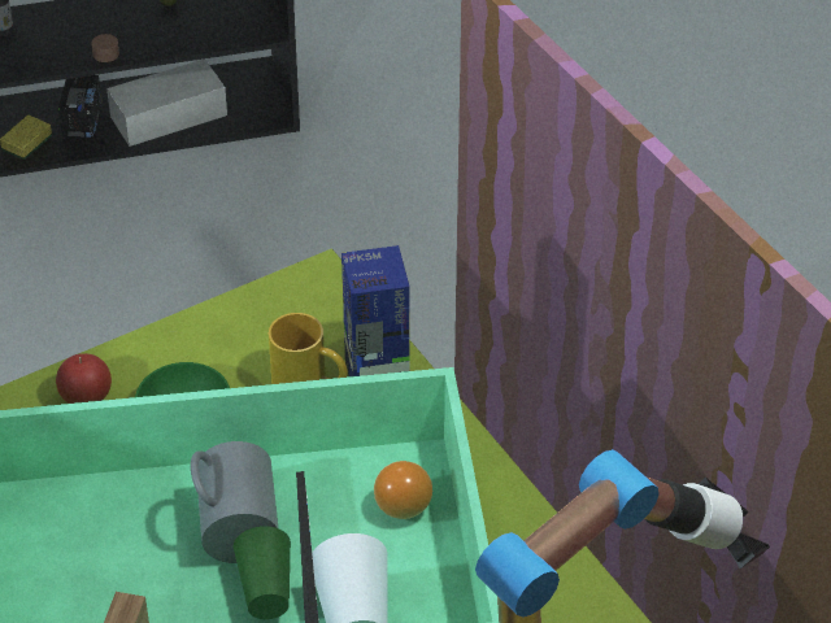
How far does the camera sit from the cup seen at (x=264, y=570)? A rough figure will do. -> 2.5 m
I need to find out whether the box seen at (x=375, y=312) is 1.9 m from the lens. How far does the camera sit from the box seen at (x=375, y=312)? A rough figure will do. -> 2.7 m
